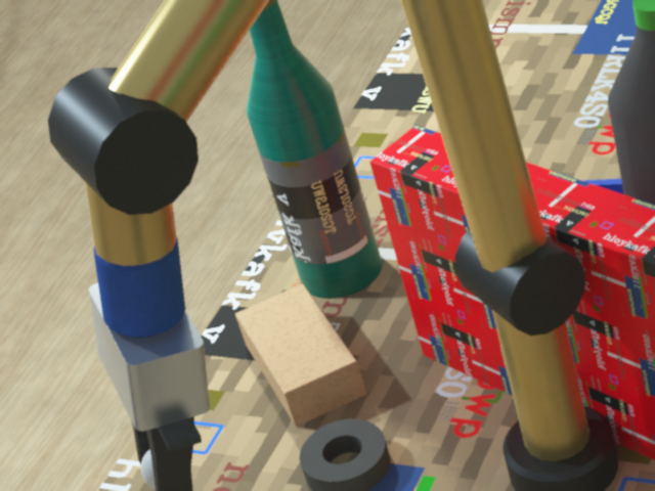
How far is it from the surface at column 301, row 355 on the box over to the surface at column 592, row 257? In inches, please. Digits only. 12.6
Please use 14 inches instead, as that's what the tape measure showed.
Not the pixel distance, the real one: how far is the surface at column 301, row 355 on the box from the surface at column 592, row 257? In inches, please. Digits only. 14
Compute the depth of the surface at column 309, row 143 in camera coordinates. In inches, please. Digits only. 65.2
